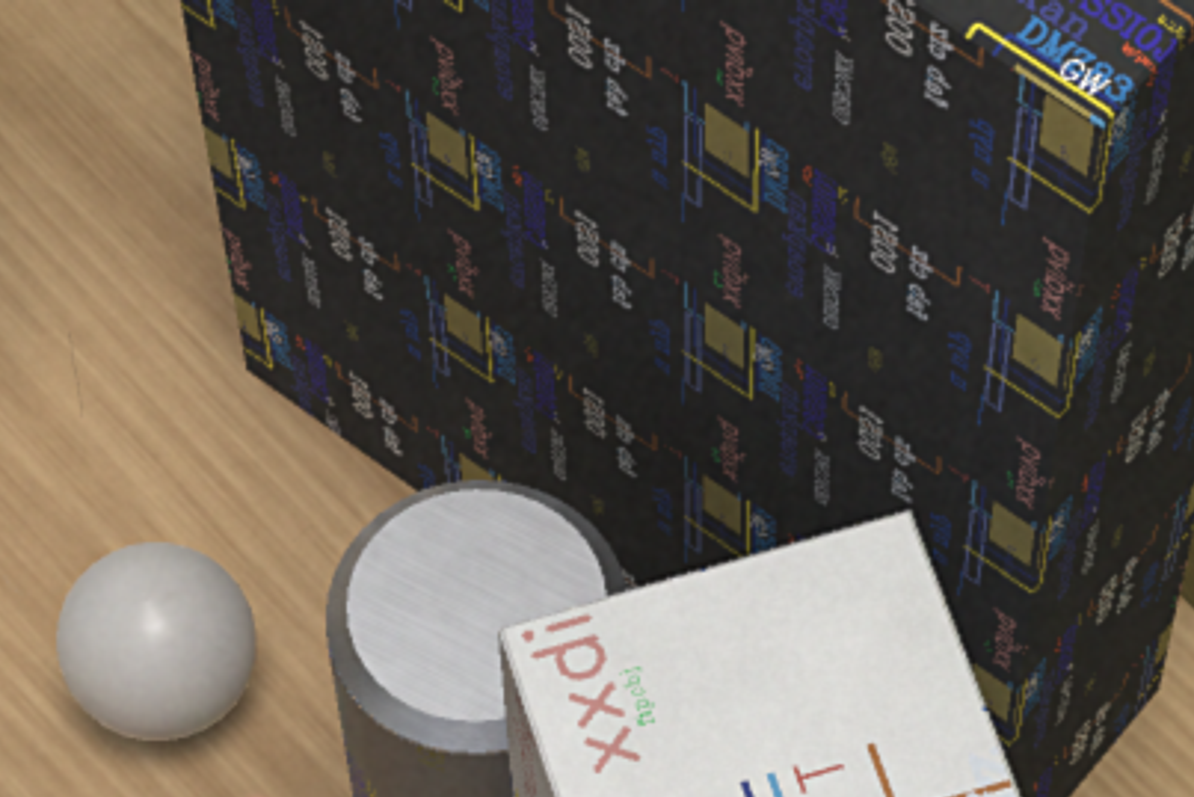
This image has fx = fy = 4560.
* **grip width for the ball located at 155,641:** 0.04 m.
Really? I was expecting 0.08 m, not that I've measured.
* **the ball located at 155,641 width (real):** 0.04 m.
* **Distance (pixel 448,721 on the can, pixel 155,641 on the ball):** 0.13 m.
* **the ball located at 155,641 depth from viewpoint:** 0.89 m.
